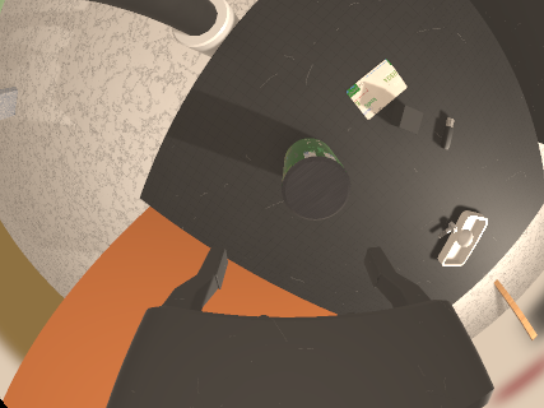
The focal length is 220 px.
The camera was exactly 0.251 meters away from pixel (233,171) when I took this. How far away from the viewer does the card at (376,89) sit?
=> The distance between the lens and the card at (376,89) is 0.192 meters.
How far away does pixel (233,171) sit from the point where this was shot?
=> Pixel (233,171) is at a depth of 0.251 meters.
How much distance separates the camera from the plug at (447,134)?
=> The camera is separated from the plug at (447,134) by 0.193 meters.
